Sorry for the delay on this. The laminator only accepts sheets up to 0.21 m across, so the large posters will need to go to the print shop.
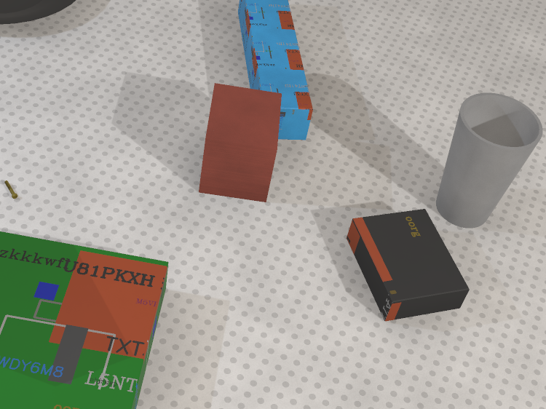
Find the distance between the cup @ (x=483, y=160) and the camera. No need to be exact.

About 0.73 m

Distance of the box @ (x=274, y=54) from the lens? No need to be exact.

About 0.87 m

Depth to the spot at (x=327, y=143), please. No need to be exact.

About 0.85 m

